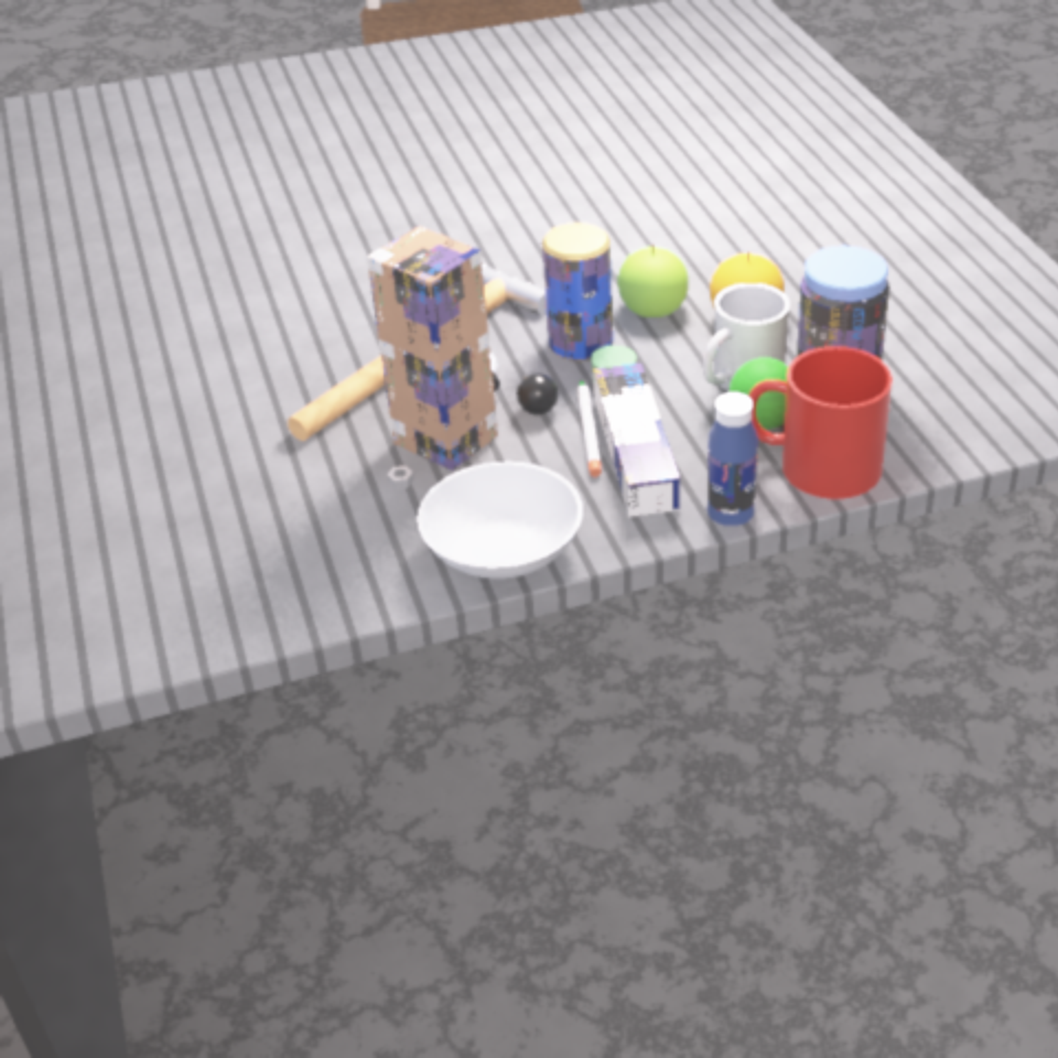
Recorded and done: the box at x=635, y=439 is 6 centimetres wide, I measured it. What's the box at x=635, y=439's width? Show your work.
Real size = 6.0 cm, as given
Answer: 6.0 cm
